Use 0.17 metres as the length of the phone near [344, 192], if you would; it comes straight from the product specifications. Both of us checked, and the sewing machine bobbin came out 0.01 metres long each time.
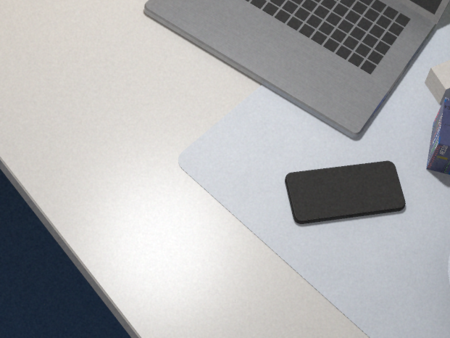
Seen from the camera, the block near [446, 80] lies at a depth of 2 metres.
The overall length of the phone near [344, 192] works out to 0.17 metres.
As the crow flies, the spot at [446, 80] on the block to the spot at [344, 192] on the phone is 0.25 metres.
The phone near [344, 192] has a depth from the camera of 1.9 metres.
